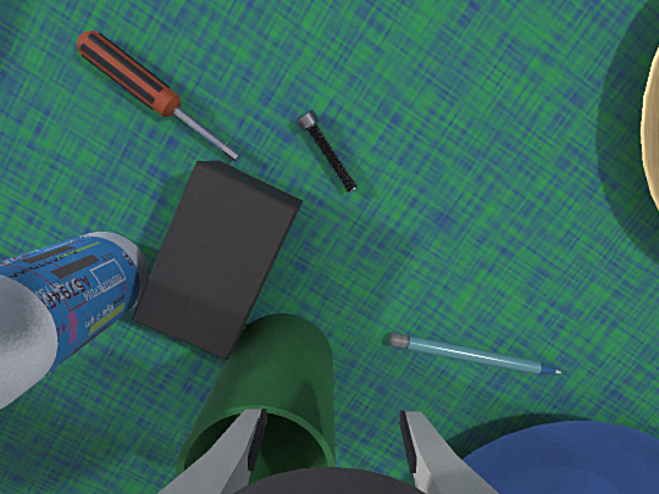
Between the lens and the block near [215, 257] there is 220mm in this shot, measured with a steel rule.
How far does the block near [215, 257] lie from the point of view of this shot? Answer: 220mm.
